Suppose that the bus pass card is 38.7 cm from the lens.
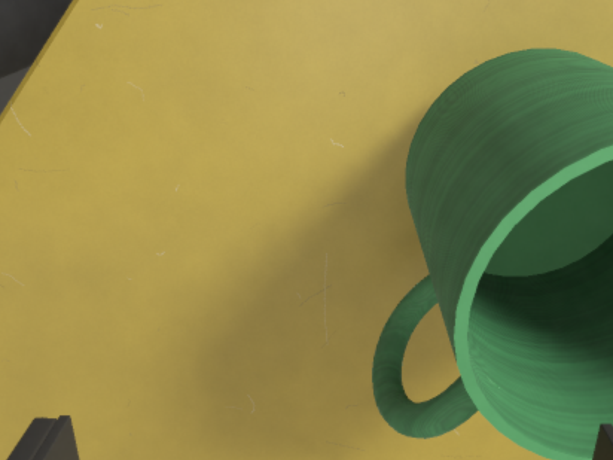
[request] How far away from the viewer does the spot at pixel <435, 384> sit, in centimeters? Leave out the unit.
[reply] 26.6
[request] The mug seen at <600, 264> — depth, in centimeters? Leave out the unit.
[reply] 22.3
